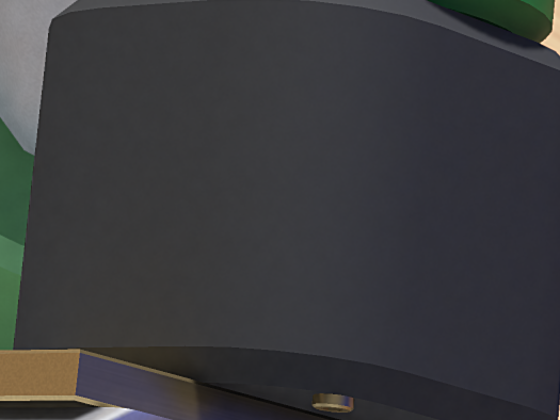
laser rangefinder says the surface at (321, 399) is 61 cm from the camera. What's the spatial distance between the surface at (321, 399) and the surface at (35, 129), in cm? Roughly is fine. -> 41 cm.
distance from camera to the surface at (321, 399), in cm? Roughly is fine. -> 61 cm.
